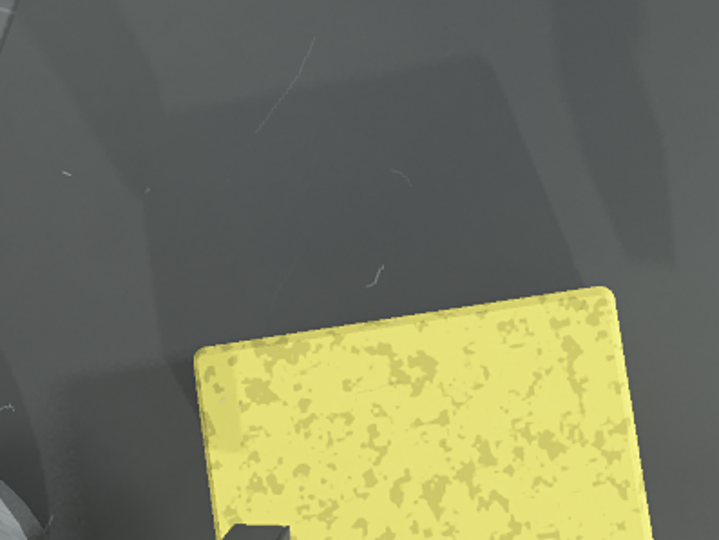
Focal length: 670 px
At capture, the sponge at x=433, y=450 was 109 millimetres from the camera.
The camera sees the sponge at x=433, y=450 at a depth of 109 millimetres.
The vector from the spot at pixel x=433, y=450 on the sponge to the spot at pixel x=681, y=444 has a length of 55 millimetres.
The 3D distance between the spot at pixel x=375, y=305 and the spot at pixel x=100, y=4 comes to 93 millimetres.
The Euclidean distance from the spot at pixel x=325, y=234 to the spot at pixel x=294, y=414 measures 45 millimetres.
